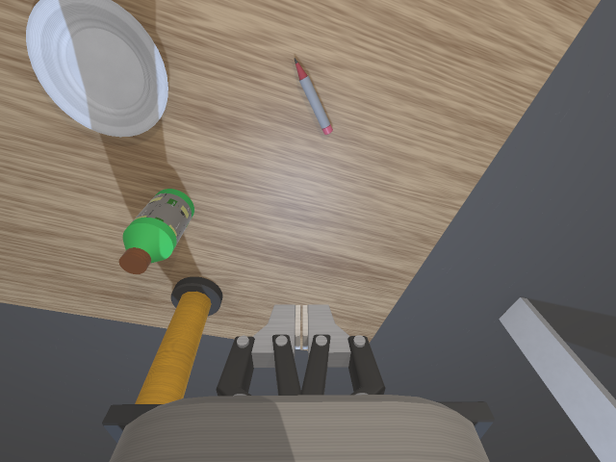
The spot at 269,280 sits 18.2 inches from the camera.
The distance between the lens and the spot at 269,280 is 18.2 inches.
